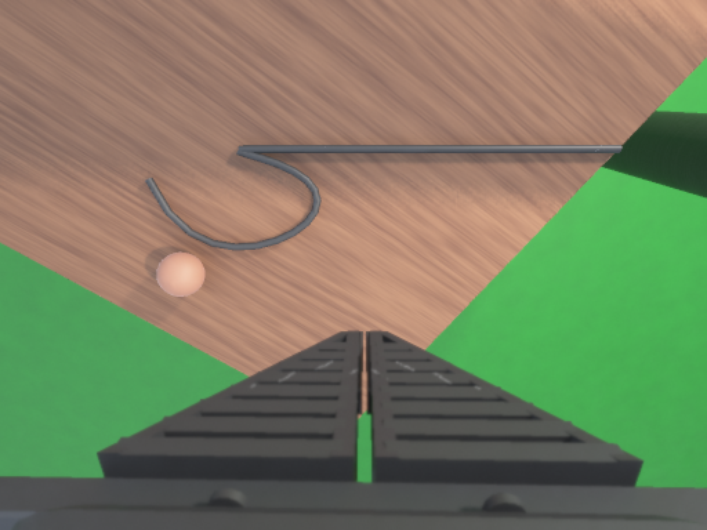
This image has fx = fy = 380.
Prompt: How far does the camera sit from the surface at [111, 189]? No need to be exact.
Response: ~13 inches.

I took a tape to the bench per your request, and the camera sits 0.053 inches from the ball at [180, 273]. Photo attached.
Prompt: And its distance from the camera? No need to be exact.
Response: It looks closer to 13 inches, so I'd double-check that 0.053 inches.

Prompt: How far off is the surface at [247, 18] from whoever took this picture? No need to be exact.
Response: ~11 inches.

